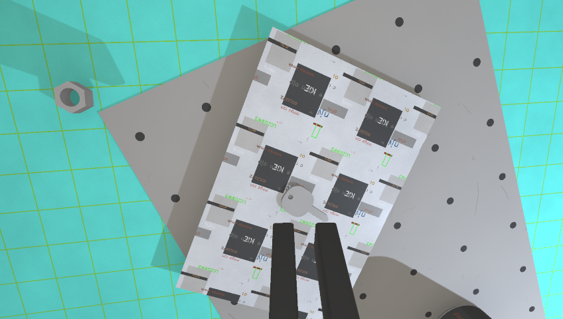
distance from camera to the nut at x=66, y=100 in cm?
Approximately 18.4 cm.
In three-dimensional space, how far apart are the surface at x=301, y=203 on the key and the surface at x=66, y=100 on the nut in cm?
They're about 18.8 cm apart.
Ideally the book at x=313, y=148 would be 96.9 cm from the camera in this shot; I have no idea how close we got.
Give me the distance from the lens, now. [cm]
I'd estimate 20 cm.
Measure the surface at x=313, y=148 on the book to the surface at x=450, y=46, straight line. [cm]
Roughly 14.5 cm.
